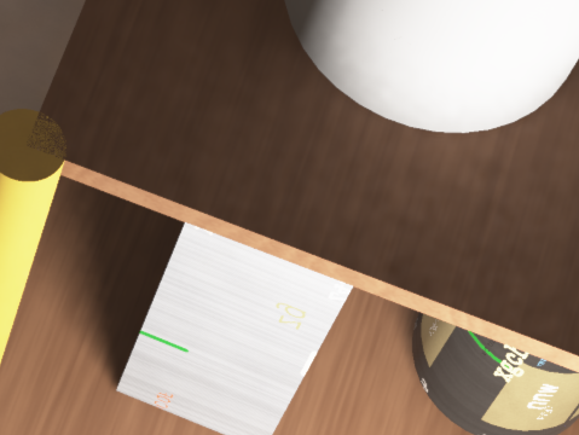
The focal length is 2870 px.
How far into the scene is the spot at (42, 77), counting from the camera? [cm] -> around 126.3 centimeters
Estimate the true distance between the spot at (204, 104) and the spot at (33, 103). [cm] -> around 53 centimeters
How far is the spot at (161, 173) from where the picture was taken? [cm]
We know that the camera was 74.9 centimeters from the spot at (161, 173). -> 74.9 centimeters
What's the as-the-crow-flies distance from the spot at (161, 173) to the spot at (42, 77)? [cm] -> around 52.2 centimeters
